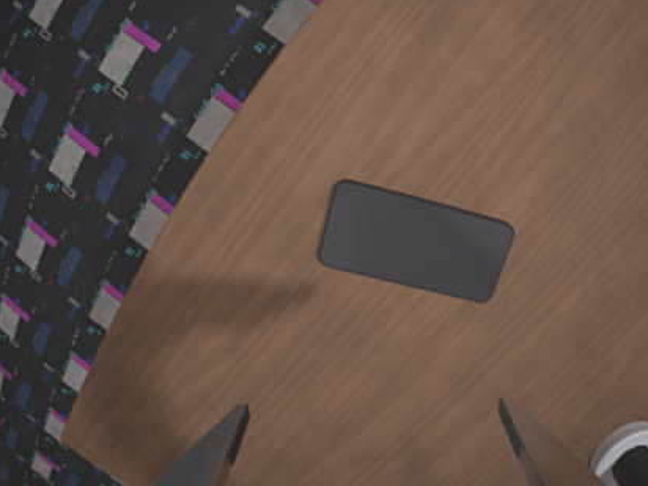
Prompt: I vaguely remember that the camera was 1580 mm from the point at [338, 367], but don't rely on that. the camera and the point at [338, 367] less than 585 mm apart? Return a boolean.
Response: True

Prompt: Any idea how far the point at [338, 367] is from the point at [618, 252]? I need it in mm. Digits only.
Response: 266

